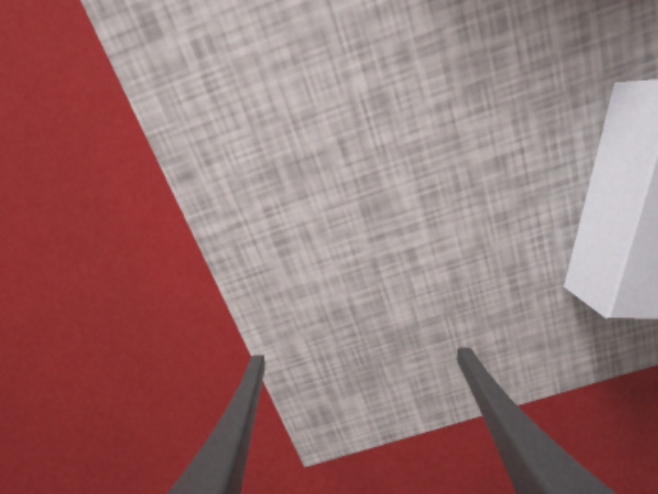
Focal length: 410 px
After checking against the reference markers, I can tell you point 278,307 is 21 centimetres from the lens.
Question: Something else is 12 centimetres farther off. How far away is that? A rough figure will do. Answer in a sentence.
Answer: It works out to 33 centimetres.

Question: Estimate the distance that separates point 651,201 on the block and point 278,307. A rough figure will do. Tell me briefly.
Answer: Straight-line distance, point 651,201 on the block to point 278,307: 17 centimetres.

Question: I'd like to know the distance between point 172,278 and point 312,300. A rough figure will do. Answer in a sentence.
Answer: The Euclidean distance from point 172,278 to point 312,300 measures 7 centimetres.

